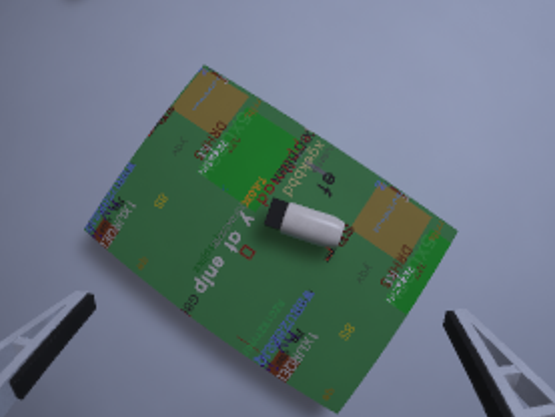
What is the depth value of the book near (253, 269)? 220 millimetres
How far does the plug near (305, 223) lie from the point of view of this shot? 205 millimetres
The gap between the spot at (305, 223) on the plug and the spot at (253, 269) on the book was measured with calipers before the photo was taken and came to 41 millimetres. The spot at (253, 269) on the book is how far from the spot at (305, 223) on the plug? 41 millimetres
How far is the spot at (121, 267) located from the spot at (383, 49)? 232 millimetres
